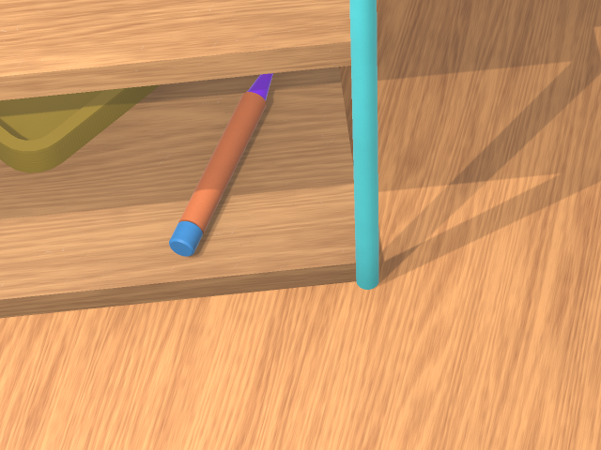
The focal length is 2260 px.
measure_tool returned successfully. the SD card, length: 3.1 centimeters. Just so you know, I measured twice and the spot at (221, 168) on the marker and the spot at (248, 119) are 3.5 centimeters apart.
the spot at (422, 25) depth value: 125.7 centimeters
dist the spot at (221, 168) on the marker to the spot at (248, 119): 3.5 centimeters
